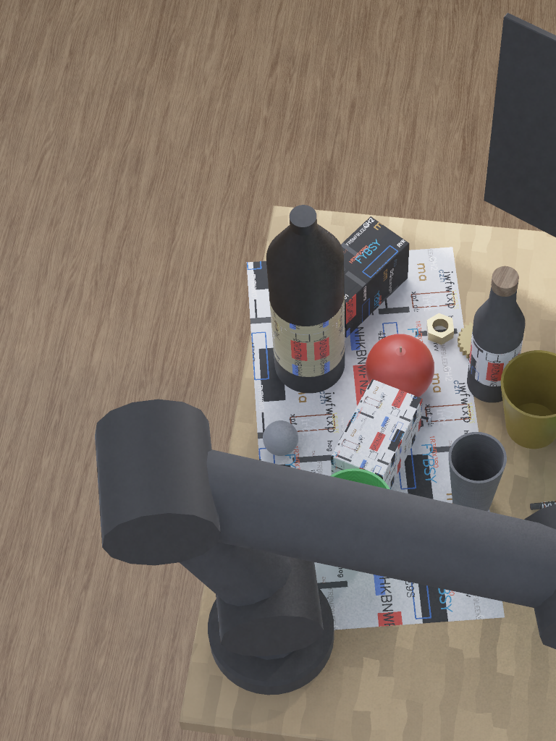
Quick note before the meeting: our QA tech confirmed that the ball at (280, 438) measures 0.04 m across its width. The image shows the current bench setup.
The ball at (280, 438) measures 0.04 m across.
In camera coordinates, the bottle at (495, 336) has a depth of 1.87 m.
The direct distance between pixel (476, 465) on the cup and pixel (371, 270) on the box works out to 0.27 m.
